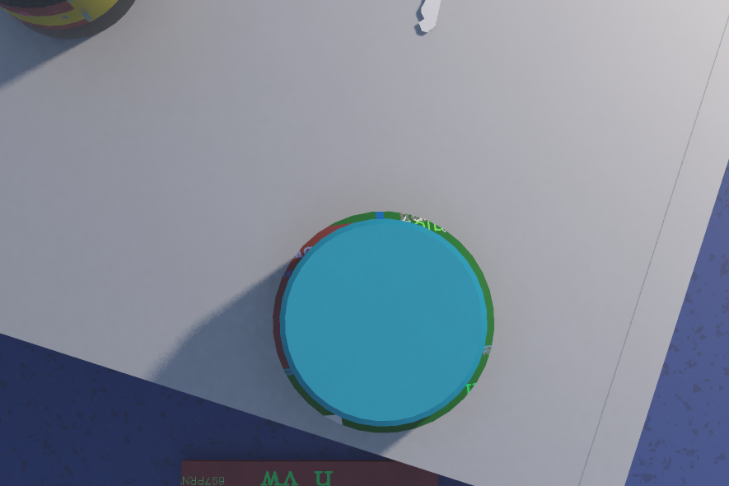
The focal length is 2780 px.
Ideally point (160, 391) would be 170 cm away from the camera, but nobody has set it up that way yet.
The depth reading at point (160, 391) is 134 cm.
